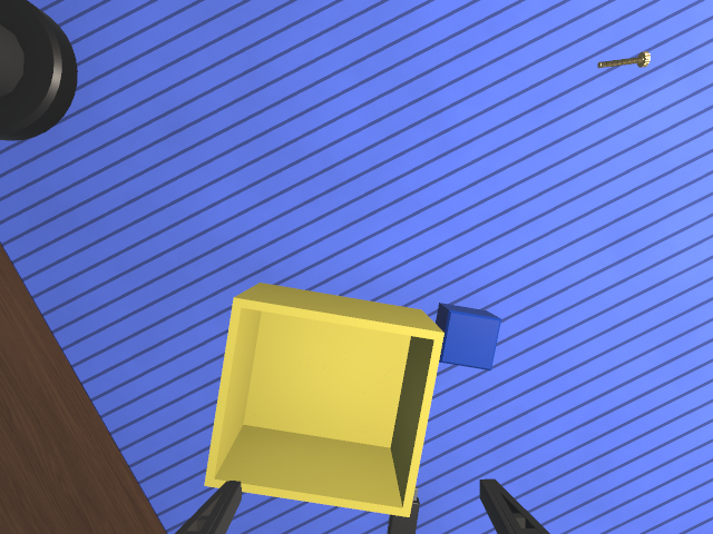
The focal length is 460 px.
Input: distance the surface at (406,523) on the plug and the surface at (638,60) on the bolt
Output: ~34.9 cm
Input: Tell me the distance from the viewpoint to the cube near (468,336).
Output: ~28.9 cm
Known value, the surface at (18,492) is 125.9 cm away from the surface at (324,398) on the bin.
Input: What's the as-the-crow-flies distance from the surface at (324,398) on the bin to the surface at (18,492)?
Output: 125.9 cm
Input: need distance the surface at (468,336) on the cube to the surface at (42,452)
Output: ~127.5 cm
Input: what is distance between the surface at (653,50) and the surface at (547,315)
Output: ~19.1 cm
